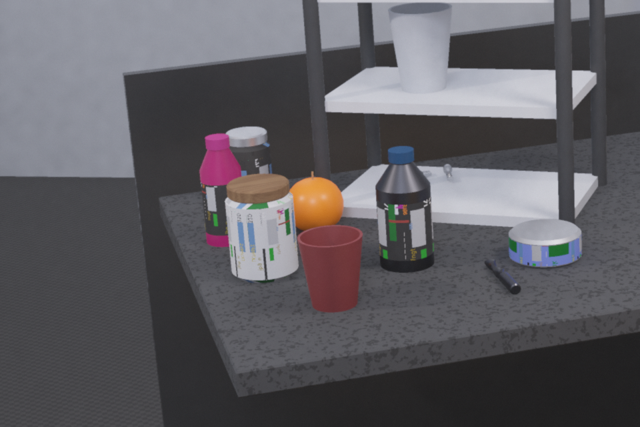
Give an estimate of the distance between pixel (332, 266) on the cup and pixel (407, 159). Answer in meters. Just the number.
0.18

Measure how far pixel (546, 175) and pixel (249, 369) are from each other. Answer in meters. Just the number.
0.67

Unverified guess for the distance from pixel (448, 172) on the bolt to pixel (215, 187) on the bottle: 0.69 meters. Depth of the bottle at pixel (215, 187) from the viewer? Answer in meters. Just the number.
1.87

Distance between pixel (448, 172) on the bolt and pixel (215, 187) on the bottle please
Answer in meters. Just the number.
0.35

